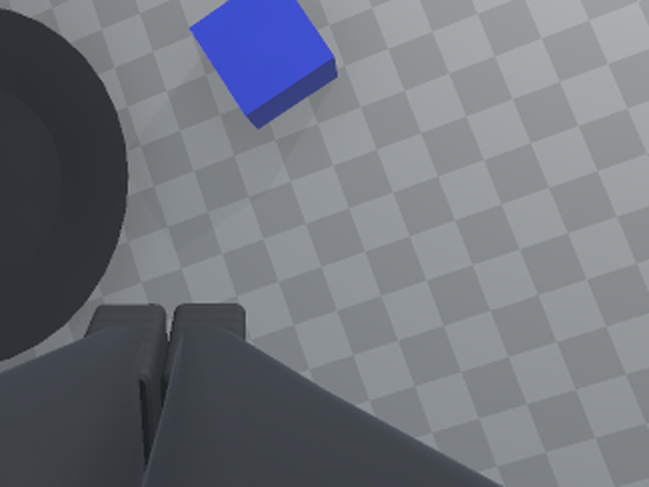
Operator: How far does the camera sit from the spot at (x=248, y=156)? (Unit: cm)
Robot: 38.4cm
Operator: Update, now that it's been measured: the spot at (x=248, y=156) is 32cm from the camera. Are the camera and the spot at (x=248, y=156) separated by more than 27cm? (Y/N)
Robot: Y
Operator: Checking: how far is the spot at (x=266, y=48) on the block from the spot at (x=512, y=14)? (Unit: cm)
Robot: 11.7cm
